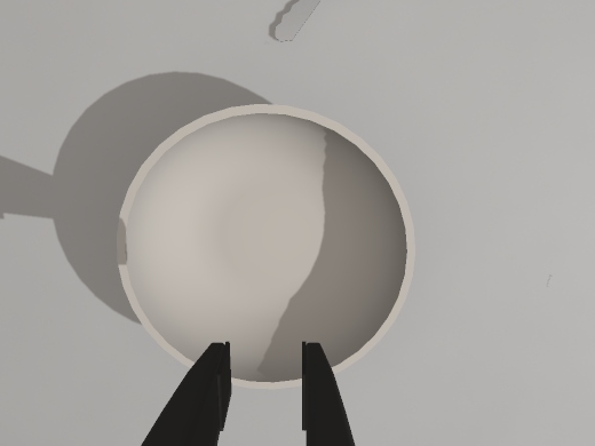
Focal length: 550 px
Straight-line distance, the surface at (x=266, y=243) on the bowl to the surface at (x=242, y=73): 0.067 m.
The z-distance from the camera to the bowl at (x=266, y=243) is 0.227 m.
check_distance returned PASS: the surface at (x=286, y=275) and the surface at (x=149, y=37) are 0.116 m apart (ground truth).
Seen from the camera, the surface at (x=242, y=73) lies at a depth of 0.233 m.
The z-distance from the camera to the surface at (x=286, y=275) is 0.25 m.
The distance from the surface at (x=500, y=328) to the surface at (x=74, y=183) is 0.206 m.
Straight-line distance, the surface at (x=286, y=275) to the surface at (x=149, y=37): 0.116 m.
